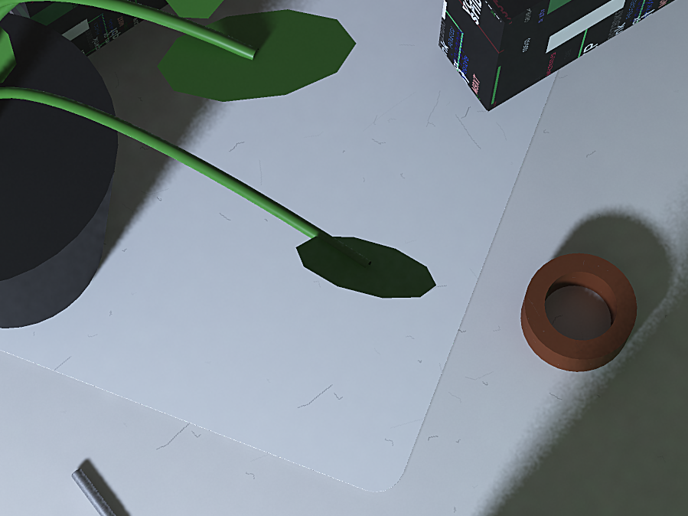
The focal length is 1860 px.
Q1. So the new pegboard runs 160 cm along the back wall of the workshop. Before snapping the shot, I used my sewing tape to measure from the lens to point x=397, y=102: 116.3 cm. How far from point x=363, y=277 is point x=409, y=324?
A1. Roughly 38.2 cm

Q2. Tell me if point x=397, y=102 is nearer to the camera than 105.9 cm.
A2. No

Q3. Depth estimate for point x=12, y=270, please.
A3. Roughly 96.8 cm

